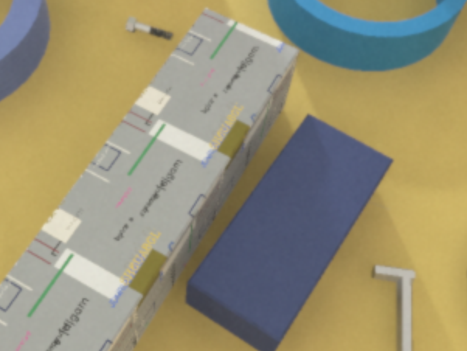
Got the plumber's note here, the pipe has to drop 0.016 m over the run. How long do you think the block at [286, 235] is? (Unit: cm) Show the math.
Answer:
Distance from the camera ≈ 25.7 cm
Endpoints: (224, 328), (345, 134)
Size in pixels = √((345 − 224)² + (328 − 134)²) = 229 px
Focal length ≈ 670 px
Actual size = distance from the camera × size in pixels ÷ focal length = 25.7 × 229 ÷ 670 = 8.8 cm
